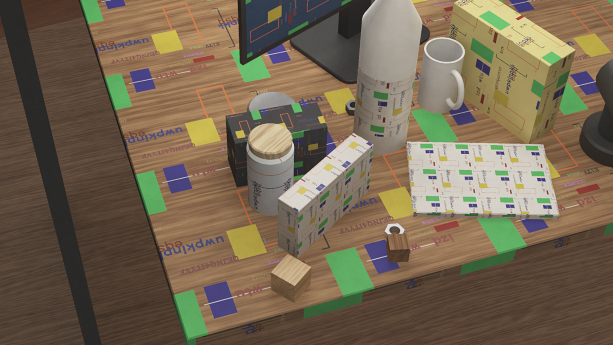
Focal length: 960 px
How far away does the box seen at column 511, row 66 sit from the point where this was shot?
5 feet.
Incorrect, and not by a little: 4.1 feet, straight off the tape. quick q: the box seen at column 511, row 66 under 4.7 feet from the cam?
Yes.
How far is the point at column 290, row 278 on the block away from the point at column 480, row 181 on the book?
1 foot.
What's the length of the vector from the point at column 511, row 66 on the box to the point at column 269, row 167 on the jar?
1.2 feet.
